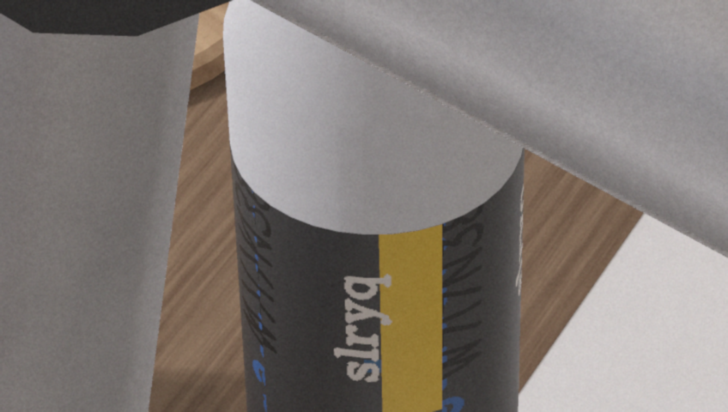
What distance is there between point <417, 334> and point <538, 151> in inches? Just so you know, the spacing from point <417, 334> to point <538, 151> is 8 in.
As the crow flies, point <417, 334> to point <538, 151> is 8 in.

